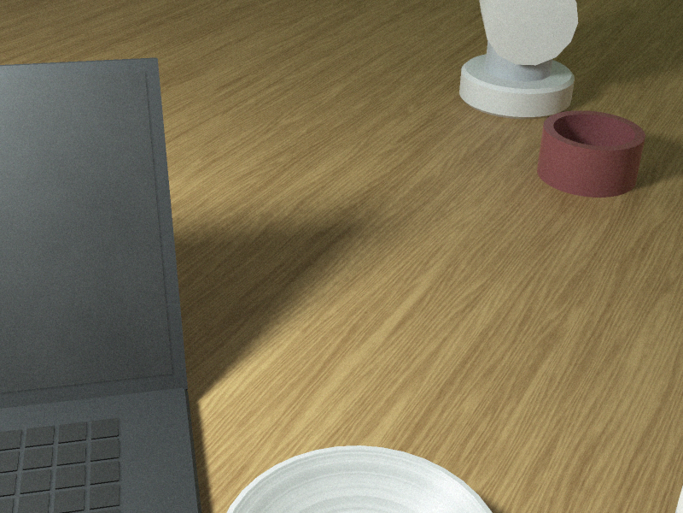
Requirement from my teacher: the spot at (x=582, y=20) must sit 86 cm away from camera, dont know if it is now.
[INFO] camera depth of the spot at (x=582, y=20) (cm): 135.3
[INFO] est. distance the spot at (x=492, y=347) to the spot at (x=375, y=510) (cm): 18.4
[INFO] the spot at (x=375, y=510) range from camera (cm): 52.6
